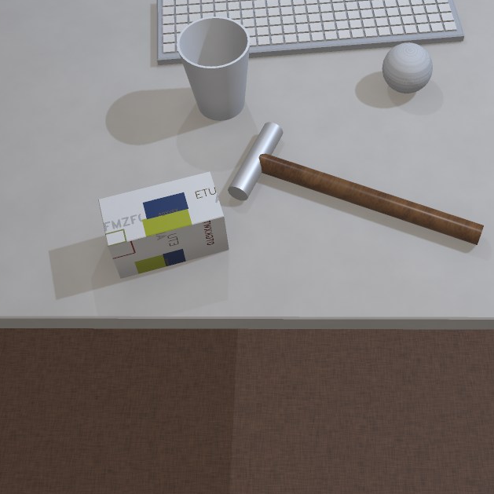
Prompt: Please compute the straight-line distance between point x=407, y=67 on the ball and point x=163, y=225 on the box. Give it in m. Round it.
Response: Straight-line distance, point x=407, y=67 on the ball to point x=163, y=225 on the box: 0.38 metres.

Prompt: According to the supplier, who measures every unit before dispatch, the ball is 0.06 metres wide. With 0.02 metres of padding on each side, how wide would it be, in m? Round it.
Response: Going by the figure you gave, it's 0.1 metres.

